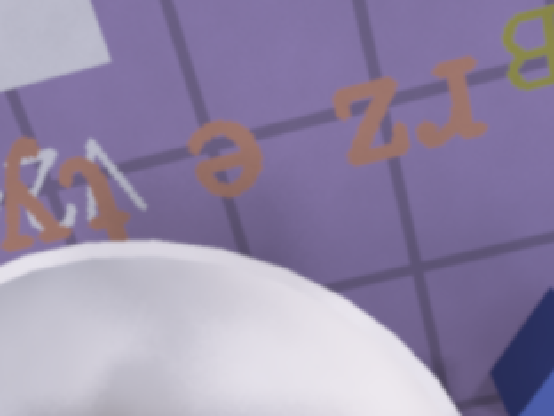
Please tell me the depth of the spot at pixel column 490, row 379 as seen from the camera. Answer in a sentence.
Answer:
The camera sees the spot at pixel column 490, row 379 at a depth of 174 mm.
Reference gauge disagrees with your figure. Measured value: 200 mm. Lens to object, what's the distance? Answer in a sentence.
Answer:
The spot at pixel column 490, row 379 sits 200 mm from the camera.
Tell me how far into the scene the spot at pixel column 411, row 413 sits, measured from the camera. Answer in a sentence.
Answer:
Measured from the camera, the spot at pixel column 411, row 413 is 174 mm away.
